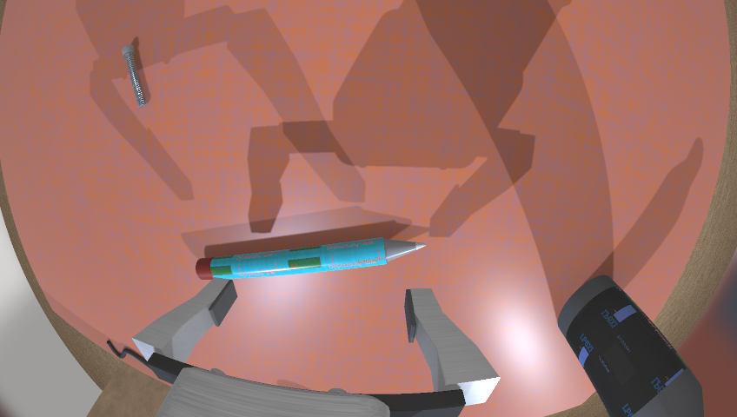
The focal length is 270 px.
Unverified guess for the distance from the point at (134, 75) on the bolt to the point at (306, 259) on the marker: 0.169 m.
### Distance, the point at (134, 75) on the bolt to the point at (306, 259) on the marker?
about 0.14 m

